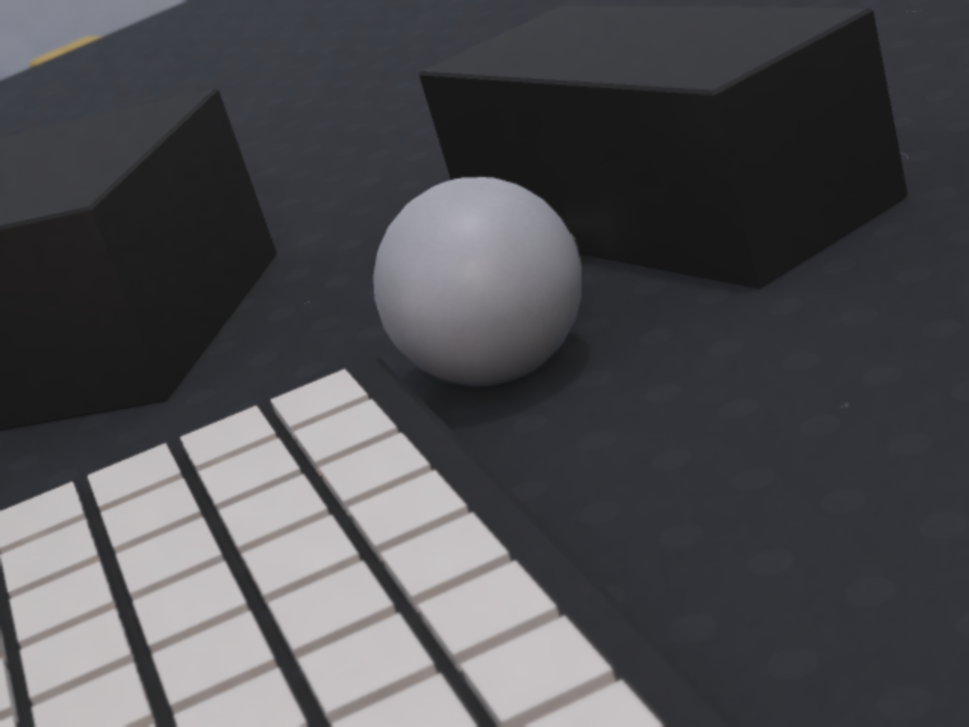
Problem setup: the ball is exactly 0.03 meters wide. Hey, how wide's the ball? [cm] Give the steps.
Physical size = 3.0 cm (from the question)
There's nothing to calculate: the width is 3.0 cm.
